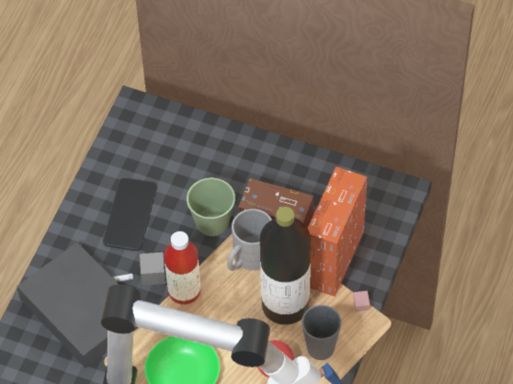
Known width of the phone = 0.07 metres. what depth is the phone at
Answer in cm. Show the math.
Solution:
Actual size = 7.0 cm (from the question)
Opposite edges: (111, 209), (148, 219)
Apparent size = sqrt((148 - 111)^2 + (219 - 209)^2) = 38 px
Focal length ≈ 1900 px
Depth = focal length * actual size / apparent size = 1900 * 7.0 / 38 = 350.0 cm
